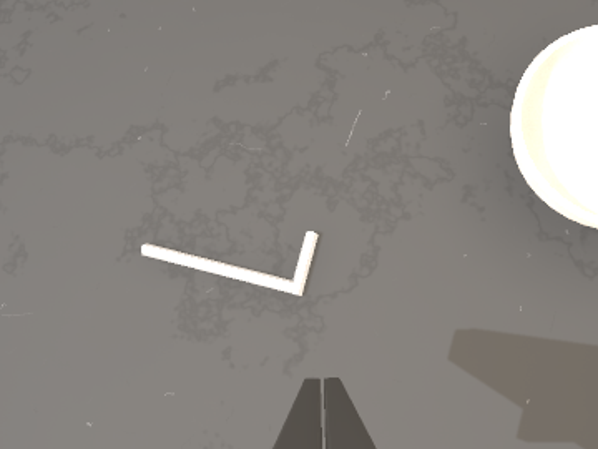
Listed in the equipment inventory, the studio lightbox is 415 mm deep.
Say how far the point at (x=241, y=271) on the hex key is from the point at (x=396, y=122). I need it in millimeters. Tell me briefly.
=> roughly 99 mm
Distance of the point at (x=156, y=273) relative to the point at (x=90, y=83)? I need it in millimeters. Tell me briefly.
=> Around 104 mm.
